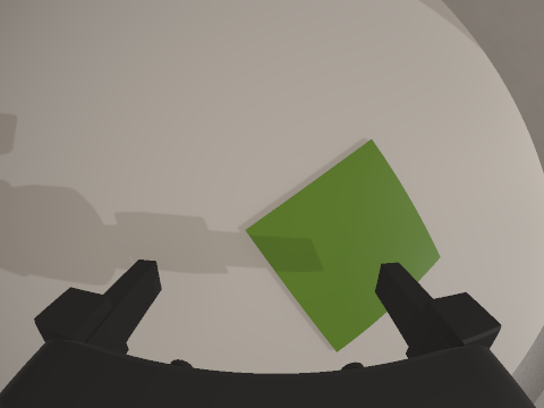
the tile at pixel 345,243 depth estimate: 134 mm
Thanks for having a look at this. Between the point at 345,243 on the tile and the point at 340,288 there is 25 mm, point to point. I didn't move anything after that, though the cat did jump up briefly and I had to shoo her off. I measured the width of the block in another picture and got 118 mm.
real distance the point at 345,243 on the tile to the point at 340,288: 25 mm
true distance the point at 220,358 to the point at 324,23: 229 mm
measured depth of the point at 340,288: 126 mm
